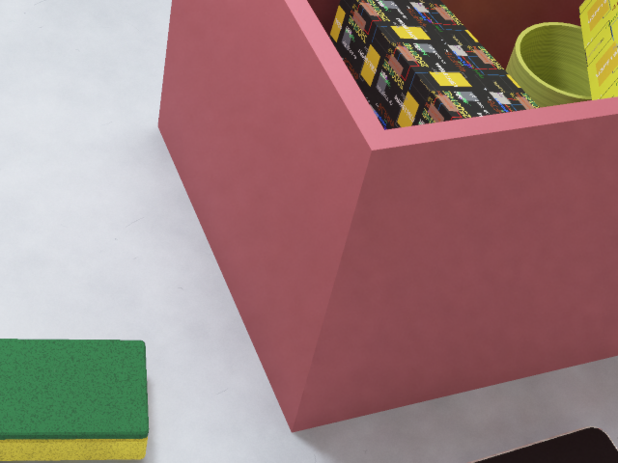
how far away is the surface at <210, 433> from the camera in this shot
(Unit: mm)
691

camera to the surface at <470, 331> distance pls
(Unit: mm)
692

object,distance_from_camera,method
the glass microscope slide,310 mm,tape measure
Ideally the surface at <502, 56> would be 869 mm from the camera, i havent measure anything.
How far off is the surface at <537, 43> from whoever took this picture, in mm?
847

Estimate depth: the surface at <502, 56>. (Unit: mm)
919

